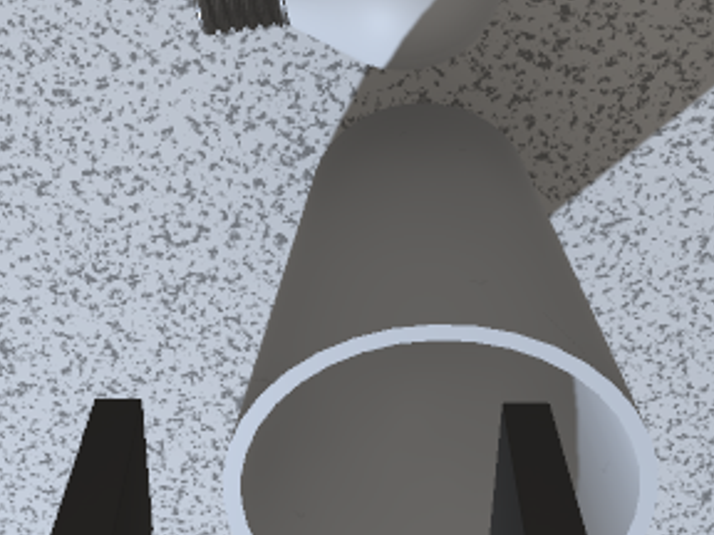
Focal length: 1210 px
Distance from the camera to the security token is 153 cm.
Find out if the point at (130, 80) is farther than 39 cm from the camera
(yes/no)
No

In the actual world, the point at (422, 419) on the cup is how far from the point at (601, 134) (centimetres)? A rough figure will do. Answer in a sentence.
The distance is about 7 cm.

